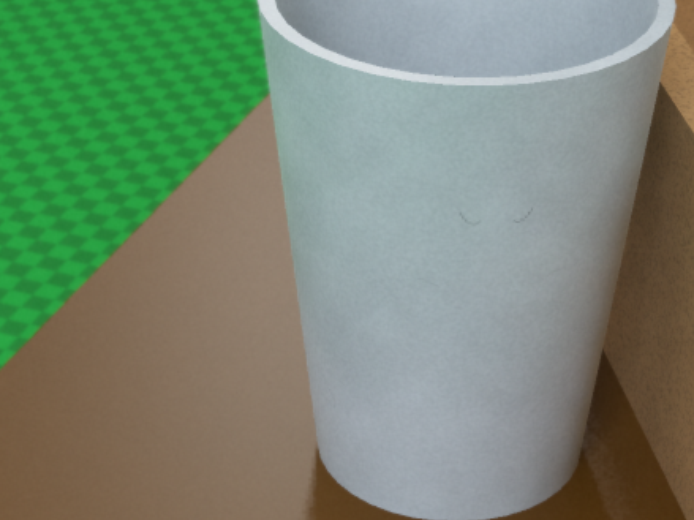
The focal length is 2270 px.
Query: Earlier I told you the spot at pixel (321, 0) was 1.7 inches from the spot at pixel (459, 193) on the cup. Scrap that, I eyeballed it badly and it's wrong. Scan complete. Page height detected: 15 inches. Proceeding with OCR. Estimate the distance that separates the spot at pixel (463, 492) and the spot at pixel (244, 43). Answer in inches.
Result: About 74.7 inches
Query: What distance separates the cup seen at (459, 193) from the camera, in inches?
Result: About 15.3 inches
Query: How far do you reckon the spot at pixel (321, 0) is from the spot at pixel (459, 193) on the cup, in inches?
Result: About 2.4 inches
